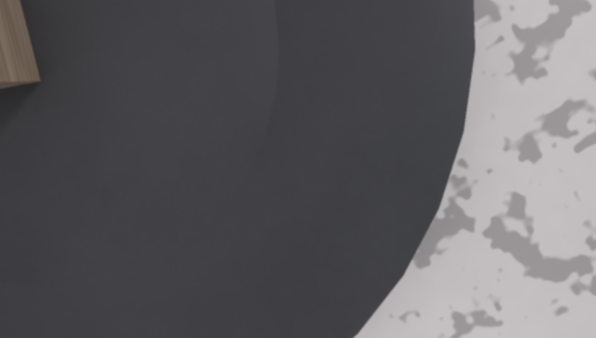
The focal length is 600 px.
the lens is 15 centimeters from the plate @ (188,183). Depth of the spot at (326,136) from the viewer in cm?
That's 14.1 cm.
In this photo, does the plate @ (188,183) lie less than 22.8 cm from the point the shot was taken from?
Yes
